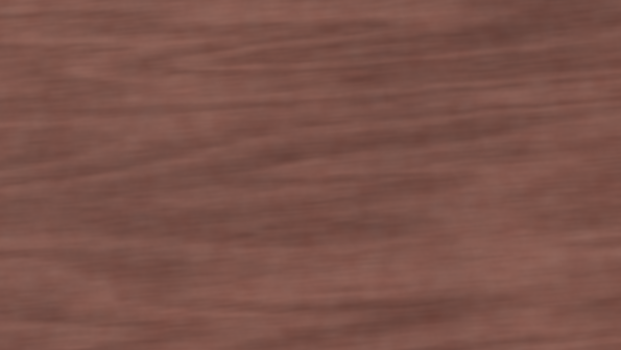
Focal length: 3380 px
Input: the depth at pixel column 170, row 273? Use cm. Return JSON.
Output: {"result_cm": 86.6}
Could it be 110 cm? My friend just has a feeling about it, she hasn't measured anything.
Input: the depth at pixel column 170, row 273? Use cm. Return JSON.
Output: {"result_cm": 86.6}
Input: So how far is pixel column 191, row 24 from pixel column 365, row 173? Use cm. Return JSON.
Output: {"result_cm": 5.8}
